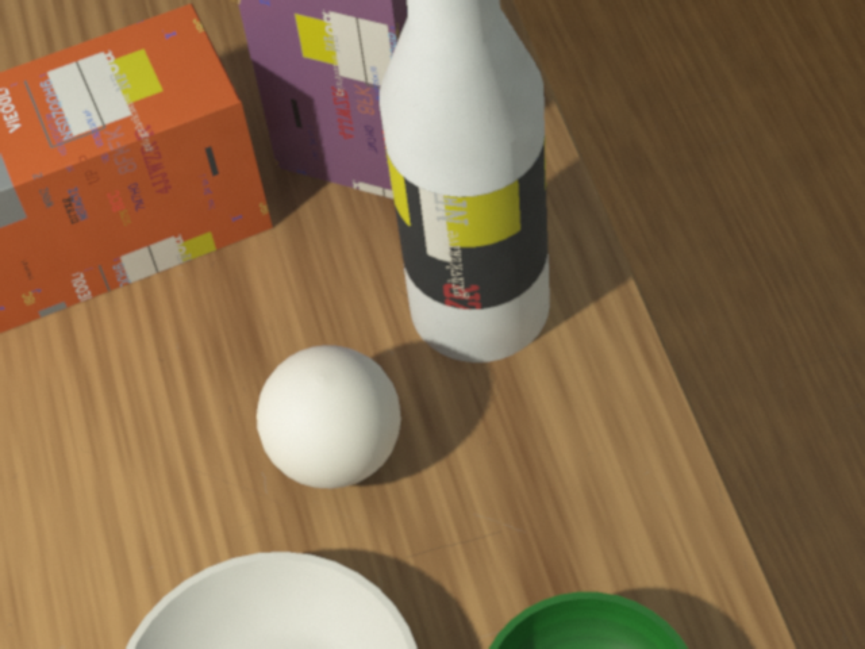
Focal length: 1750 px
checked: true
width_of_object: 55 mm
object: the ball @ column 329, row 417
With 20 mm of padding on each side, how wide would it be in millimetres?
Going by the figure you gave, it's 95 mm.
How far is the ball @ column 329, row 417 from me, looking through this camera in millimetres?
The distance between the lens and the ball @ column 329, row 417 is 664 mm.
